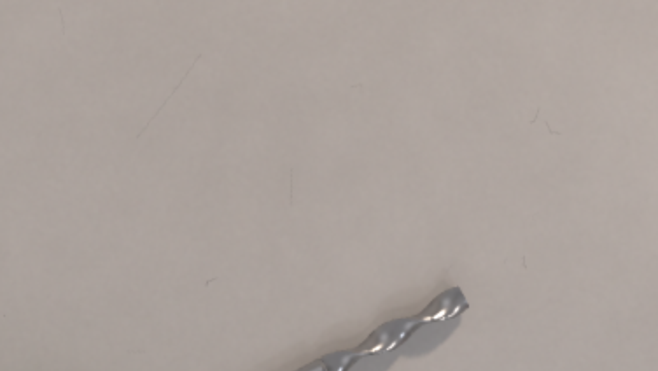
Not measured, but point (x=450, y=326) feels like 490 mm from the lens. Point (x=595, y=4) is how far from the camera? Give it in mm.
243 mm
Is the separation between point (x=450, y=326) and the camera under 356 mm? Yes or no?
Yes
